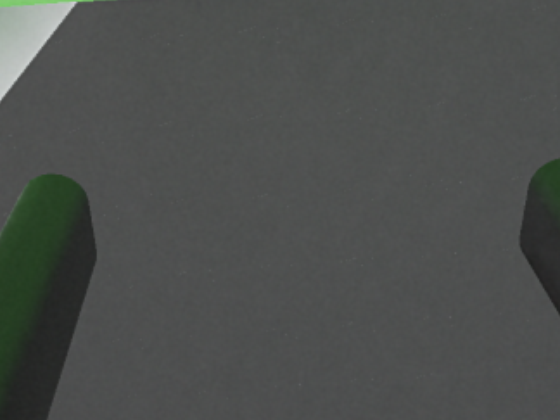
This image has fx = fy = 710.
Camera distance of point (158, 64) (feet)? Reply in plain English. Roughly 4 feet from the viewpoint.
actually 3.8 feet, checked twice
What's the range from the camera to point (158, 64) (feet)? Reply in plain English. The camera is 3.8 feet from point (158, 64).
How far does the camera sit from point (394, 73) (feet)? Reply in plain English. It's 3.9 feet away.
